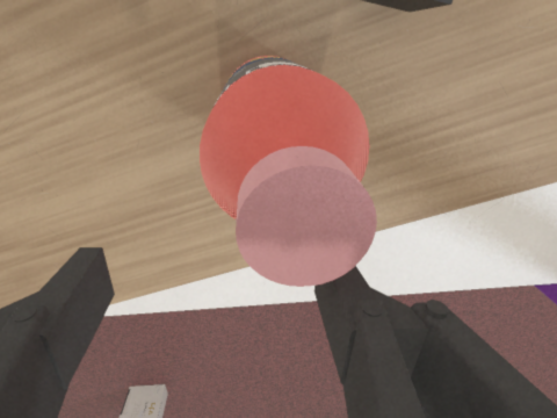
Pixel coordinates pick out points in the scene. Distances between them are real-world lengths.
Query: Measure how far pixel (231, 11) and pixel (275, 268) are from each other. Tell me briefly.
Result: roughly 16.9 cm
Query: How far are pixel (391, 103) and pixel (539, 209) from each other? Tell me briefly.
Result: My estimate is 15.1 cm.
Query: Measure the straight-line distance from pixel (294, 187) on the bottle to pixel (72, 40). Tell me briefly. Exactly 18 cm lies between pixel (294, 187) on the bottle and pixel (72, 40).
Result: I get 18 cm.
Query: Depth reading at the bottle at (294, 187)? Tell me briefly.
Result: That's 6 cm.
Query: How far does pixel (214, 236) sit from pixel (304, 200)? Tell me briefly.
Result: Straight line: 17.9 cm.
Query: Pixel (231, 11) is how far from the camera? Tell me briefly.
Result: 16.8 cm.
